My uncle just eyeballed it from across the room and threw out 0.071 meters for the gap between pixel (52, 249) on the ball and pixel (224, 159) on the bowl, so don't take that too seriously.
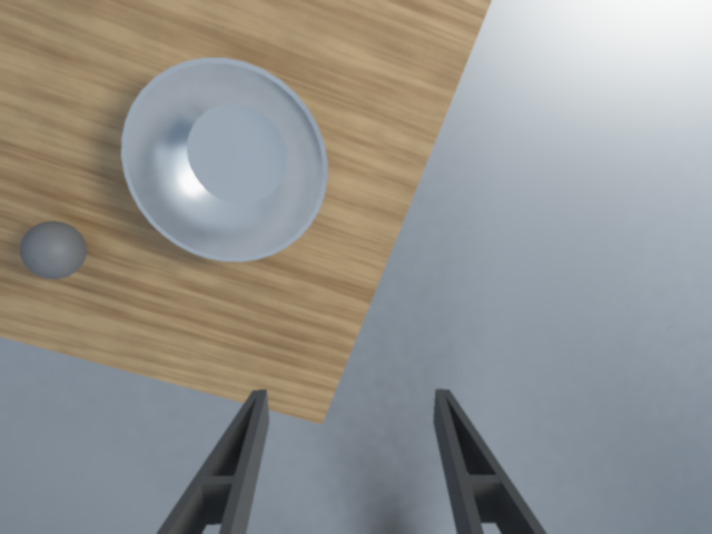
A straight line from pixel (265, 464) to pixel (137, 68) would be 0.361 meters long.
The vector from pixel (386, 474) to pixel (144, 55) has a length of 0.413 meters.
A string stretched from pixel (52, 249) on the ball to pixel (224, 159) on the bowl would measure 0.135 meters.
